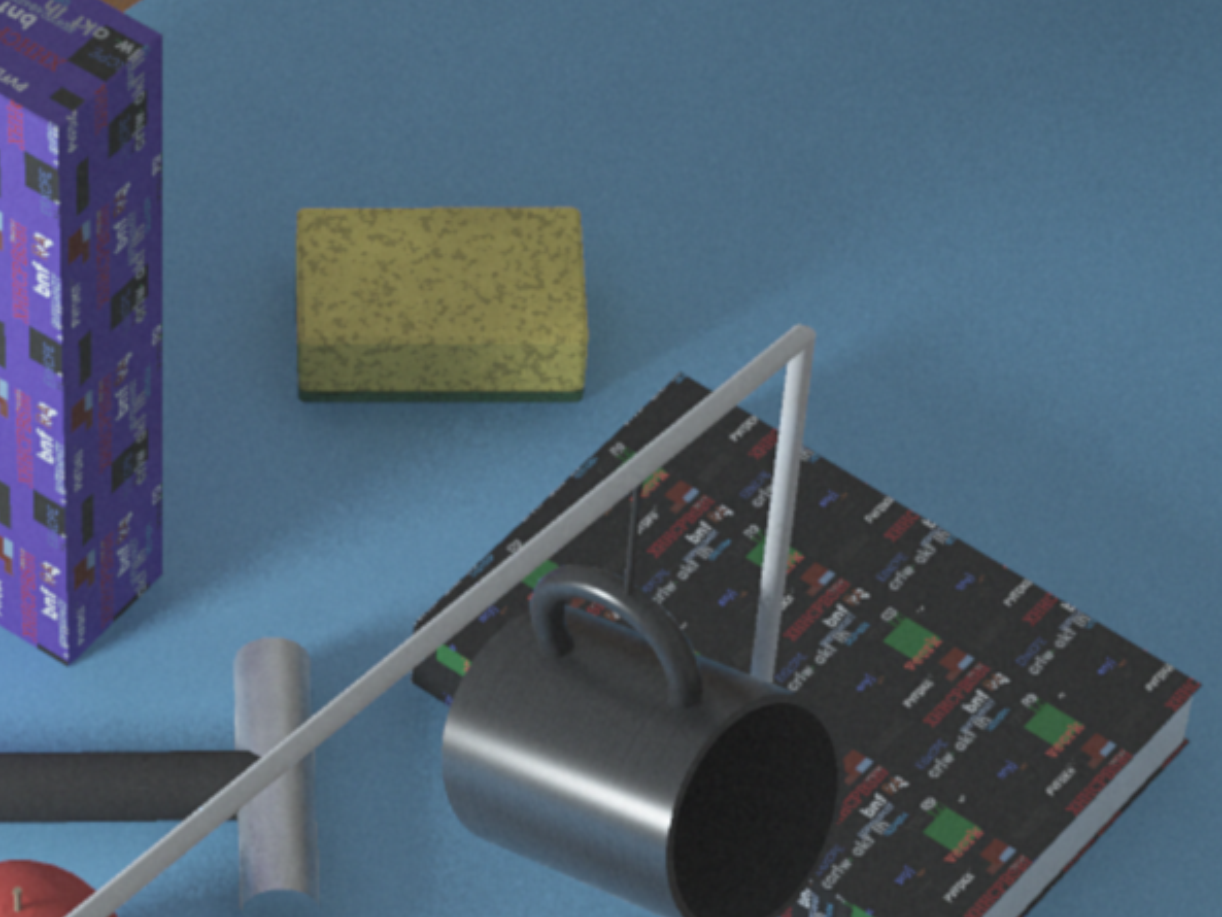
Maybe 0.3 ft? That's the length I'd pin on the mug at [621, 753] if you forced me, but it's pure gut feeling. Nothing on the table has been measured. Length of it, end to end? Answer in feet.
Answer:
0.4 ft
